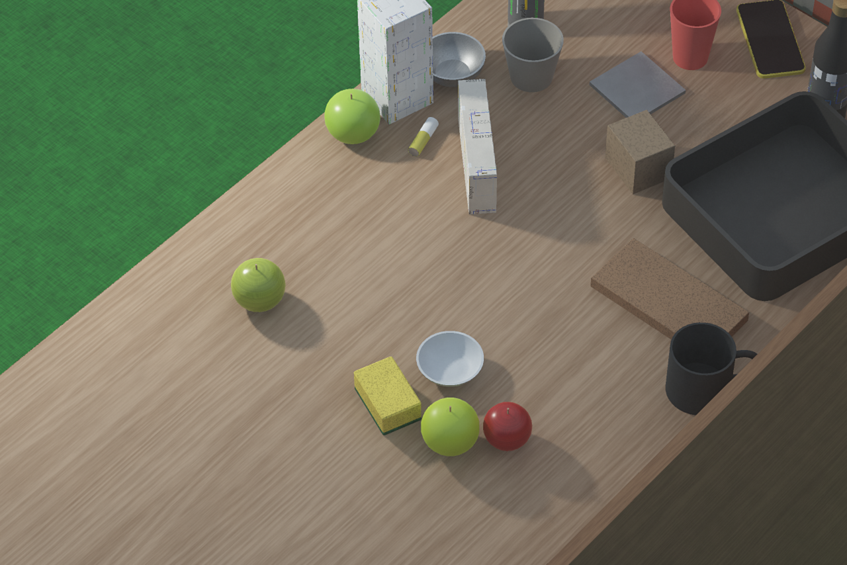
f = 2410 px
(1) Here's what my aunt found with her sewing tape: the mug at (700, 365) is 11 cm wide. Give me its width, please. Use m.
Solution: 0.11 m
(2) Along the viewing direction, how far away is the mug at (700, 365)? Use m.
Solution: Approx. 3.12 m
